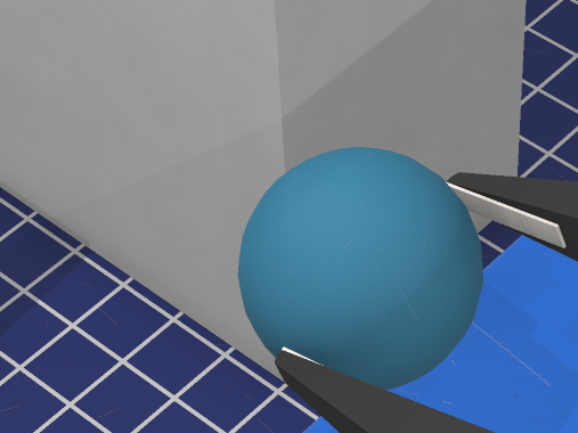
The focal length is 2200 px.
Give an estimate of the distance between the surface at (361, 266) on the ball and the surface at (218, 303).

110.9 cm.

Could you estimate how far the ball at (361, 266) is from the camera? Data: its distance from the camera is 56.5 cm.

56.5 cm.

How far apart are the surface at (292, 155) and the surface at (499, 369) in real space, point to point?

77.3 cm.

